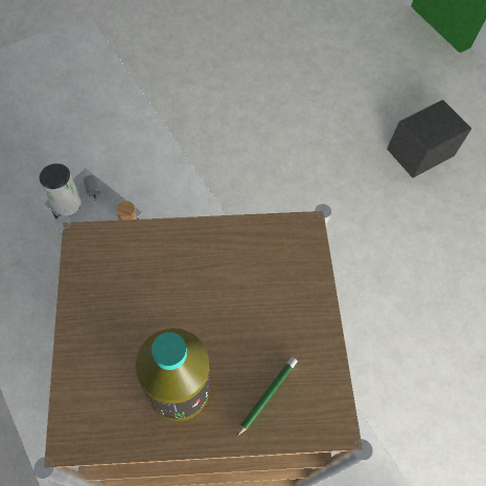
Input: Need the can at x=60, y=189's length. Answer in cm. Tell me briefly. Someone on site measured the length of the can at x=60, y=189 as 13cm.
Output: The span of the can at x=60, y=189 along its longest direction is 13 cm.
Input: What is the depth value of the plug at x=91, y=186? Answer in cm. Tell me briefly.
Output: Relative to the camera, the plug at x=91, y=186 sits at a depth of 132.3 cm.
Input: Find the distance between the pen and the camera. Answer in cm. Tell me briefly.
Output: The z-distance from the camera to the pen is 62.2 cm.
